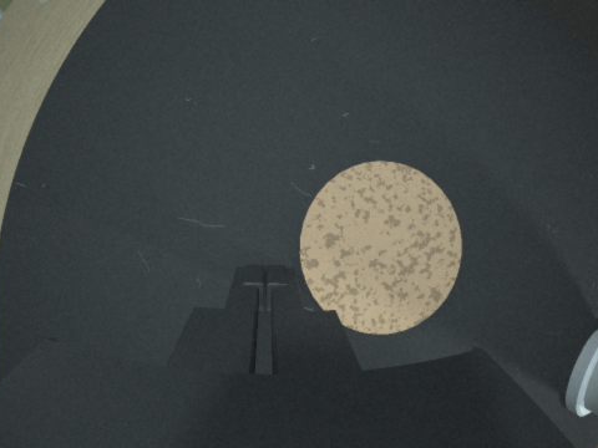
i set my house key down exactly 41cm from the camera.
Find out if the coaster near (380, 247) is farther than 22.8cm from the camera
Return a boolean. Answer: false
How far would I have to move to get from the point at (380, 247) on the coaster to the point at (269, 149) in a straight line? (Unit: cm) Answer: 8.7
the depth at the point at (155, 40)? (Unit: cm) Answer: 17.4
